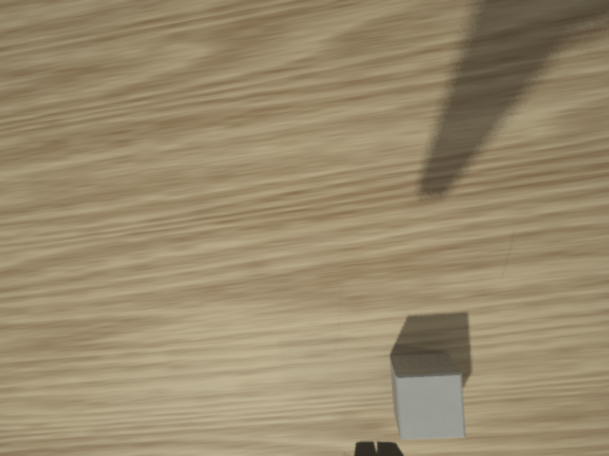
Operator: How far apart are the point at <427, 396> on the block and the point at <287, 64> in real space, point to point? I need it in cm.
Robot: 16.9
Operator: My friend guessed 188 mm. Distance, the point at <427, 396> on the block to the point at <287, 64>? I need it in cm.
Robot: 16.9
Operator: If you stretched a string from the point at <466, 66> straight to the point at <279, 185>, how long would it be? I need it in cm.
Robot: 10.7
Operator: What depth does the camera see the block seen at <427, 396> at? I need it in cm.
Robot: 19.1
